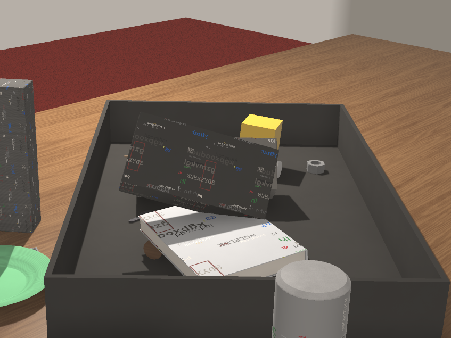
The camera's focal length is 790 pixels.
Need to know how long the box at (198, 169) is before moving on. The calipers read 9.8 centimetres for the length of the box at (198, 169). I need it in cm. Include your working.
Physical span = 9.8 cm (your figure)
So the length is 9.8 cm.
